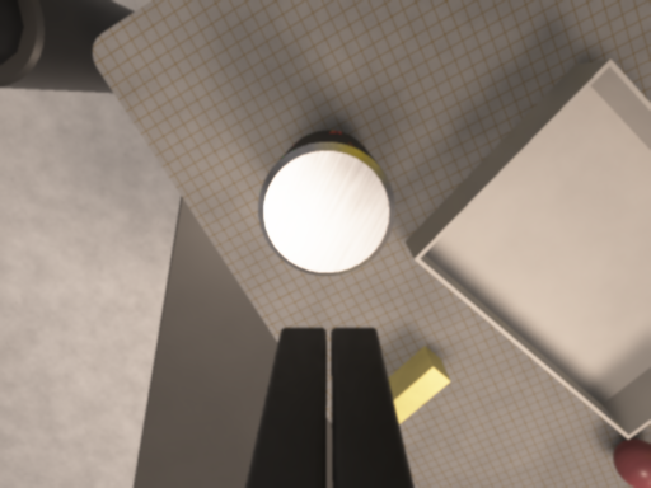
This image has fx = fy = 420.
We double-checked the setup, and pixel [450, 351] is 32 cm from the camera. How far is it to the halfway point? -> It works out to 16 cm.
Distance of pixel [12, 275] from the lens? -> The camera is 93 cm from pixel [12, 275].
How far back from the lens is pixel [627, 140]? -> The depth is 27 cm.
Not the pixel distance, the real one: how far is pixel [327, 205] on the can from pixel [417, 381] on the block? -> 17 cm
